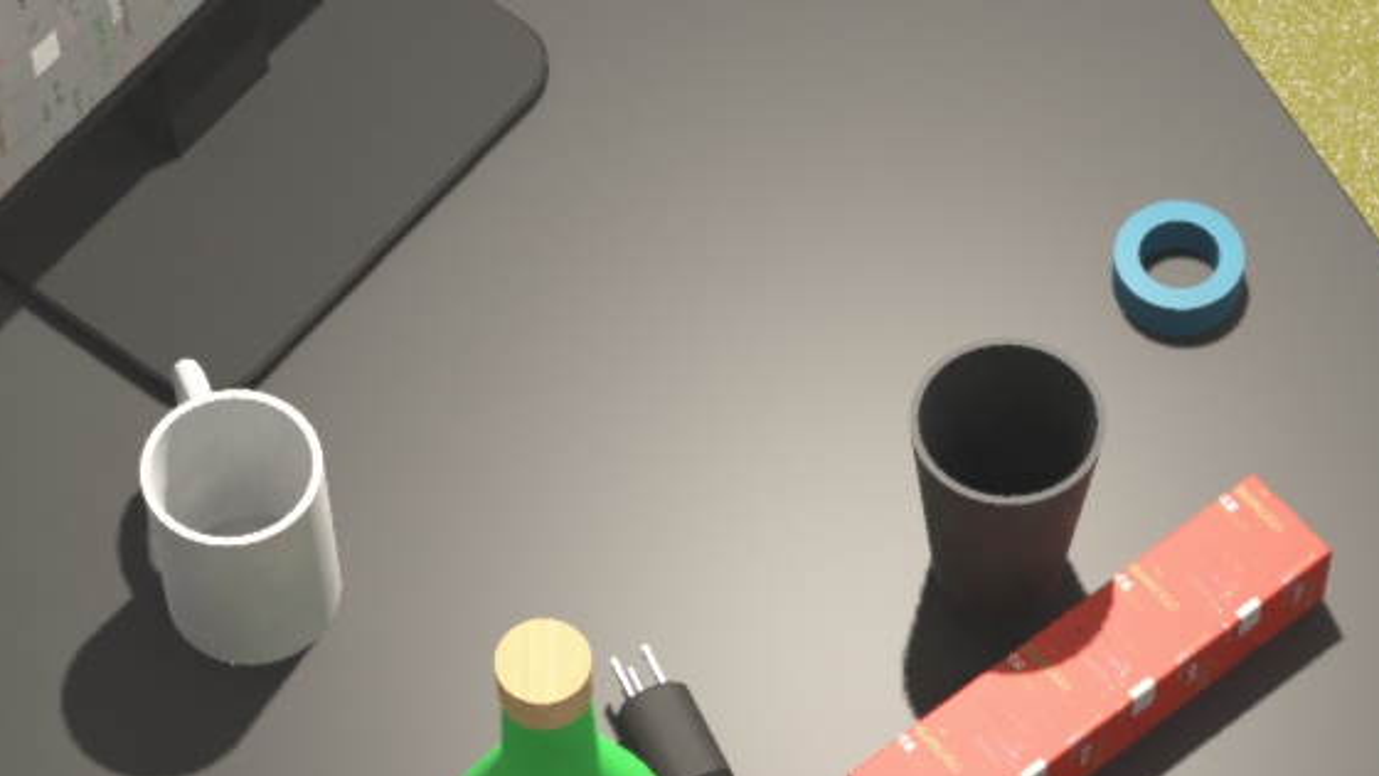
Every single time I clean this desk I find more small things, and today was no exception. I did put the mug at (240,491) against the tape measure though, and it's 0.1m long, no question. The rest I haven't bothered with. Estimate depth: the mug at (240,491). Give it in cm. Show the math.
Actual size ≈ 10.0 cm, as given
Opposite edges: (219, 392), (261, 662)
Apparent size = sqrt((261 - 219)^2 + (662 - 392)^2) = 273 px
Focal length ≈ 5060 px
Distance = focal length * actual size / apparent size = 5060 * 10.0 / 273 = 185.3 cm
